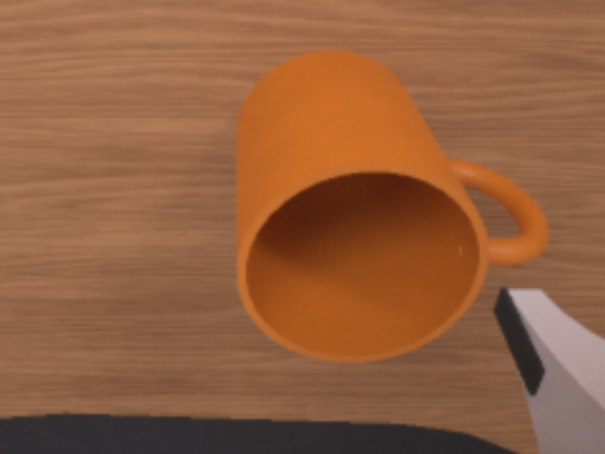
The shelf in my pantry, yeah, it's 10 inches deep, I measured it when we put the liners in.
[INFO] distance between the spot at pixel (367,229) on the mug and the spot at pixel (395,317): 2 inches.
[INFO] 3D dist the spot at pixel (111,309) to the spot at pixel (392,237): 6 inches.
